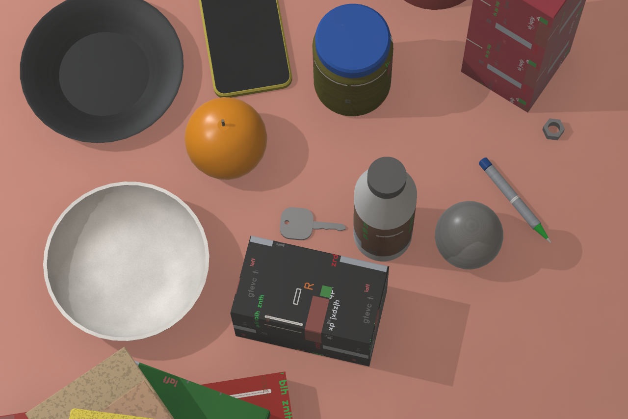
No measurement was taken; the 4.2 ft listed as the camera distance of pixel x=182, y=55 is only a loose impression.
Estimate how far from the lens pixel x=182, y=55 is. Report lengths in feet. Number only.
4.9
